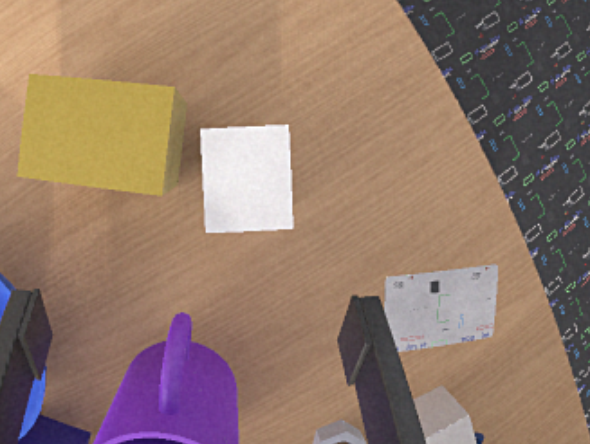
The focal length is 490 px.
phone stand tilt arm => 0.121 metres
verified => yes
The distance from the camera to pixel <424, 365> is 0.332 metres.
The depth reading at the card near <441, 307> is 0.326 metres.
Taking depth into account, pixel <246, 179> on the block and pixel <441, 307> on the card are 0.174 metres apart.
